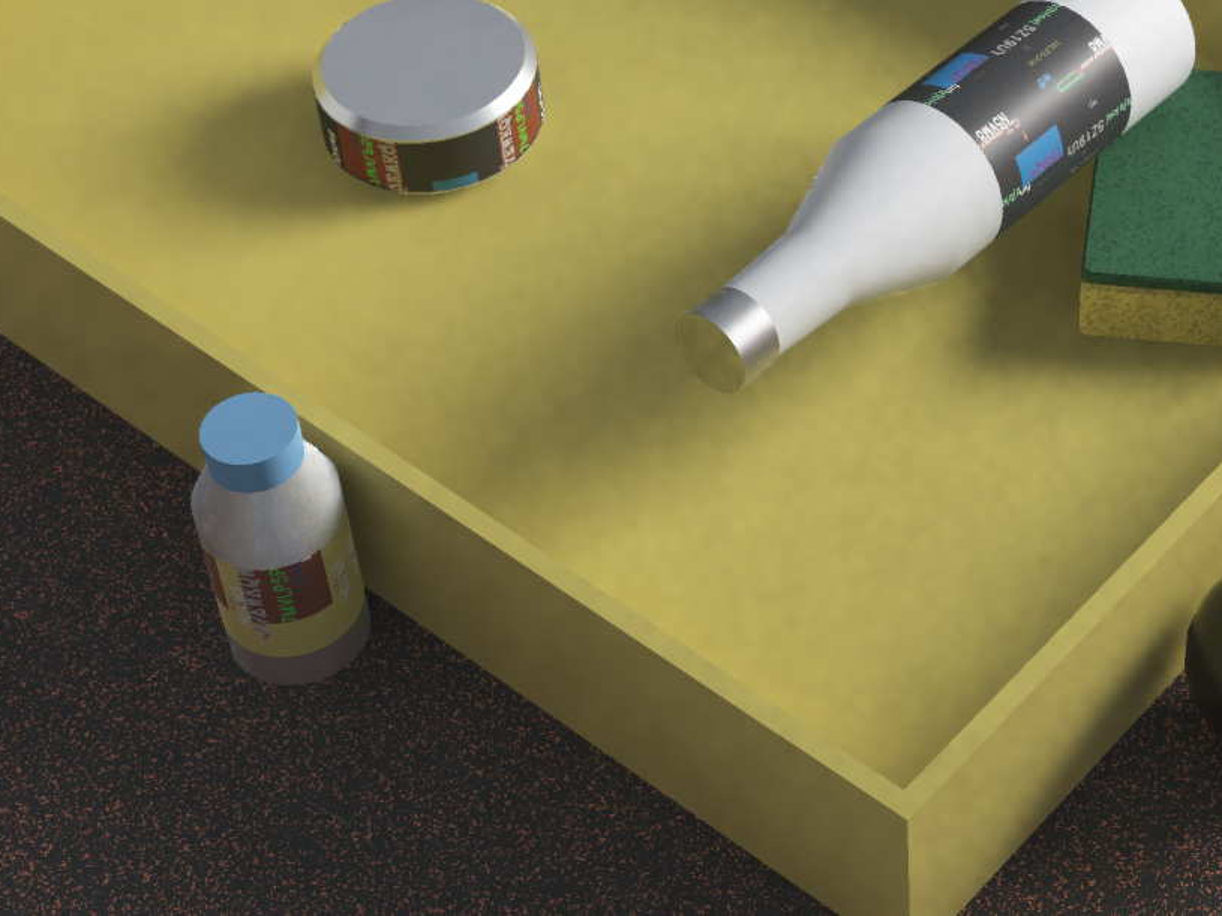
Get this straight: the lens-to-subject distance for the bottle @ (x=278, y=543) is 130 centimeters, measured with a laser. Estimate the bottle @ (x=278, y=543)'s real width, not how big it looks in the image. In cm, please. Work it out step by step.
Depth = 130.0 cm, as given
Edges: (204, 556), (348, 520)
Size in pixels = √((348 − 204)² + (556 − 520)²) = 148 px
Focal length ≈ 2950 px
Real size = depth × size in pixels / focal length = 130.0 × 148 / 2950 = 6.5 cm
